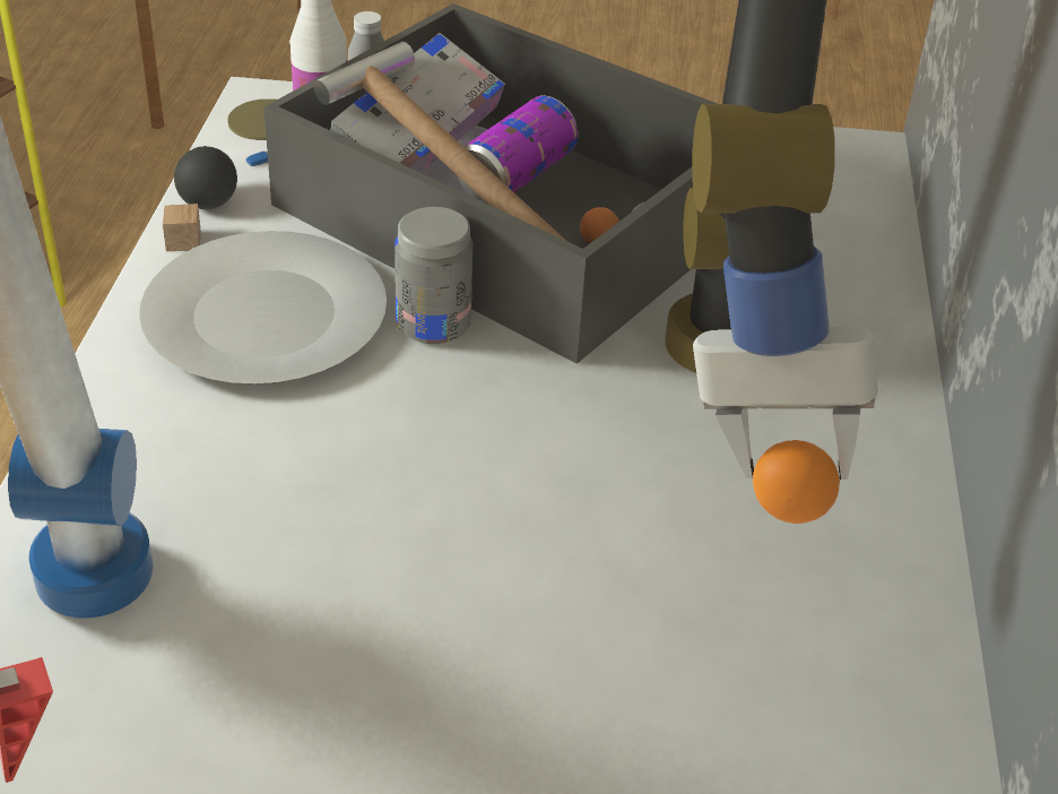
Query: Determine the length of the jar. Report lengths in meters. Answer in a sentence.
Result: My estimate is 0.13 m.
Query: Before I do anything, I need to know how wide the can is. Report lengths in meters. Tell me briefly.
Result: Probably around 0.06 m.
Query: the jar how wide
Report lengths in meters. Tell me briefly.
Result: The jar: about 0.07 m.
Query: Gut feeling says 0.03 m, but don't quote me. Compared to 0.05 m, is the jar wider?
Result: yes
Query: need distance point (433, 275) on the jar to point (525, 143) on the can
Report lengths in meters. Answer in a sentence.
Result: I'd say 0.2 m.
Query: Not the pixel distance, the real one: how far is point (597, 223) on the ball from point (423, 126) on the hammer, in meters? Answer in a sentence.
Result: My estimate is 0.2 m.
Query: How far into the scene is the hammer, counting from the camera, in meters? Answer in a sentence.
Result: That's 1.43 m.
